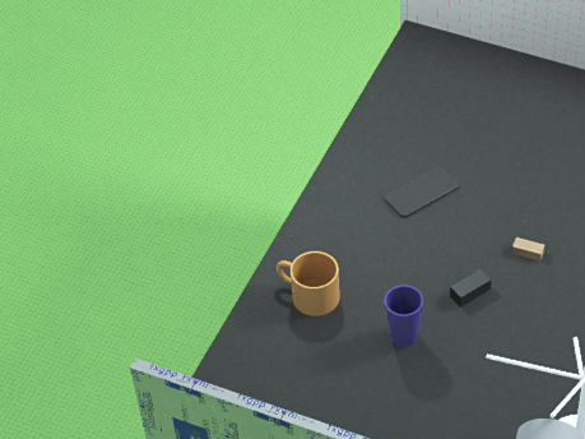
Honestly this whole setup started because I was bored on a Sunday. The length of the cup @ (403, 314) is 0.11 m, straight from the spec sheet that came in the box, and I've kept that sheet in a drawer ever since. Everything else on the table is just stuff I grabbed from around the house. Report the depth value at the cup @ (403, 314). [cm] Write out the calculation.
Actual size: about 11.0 cm, as given
Endpoints: (404, 286), (404, 346)
Size in pixels = 346 - 286 = 60 px
Focal length: about 1610 px
Distance from the camera = focal length * actual size / size in pixels = 1610 * 11.0 / 60 = 295.2 cm
